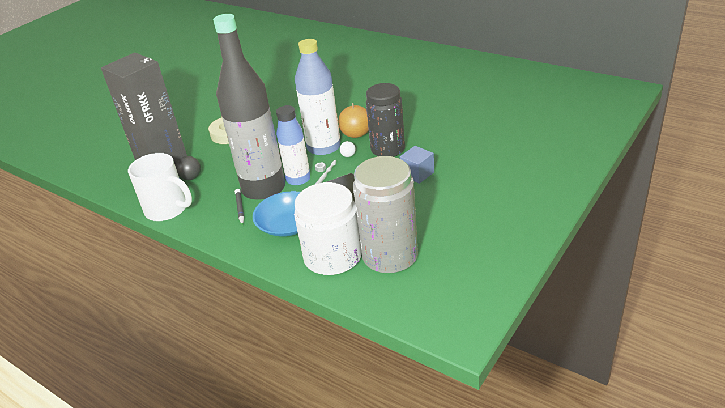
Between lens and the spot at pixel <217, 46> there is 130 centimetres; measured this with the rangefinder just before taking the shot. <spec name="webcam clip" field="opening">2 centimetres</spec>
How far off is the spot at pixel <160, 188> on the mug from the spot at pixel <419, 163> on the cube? Approximately 33 centimetres.
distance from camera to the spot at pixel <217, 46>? 130 centimetres.
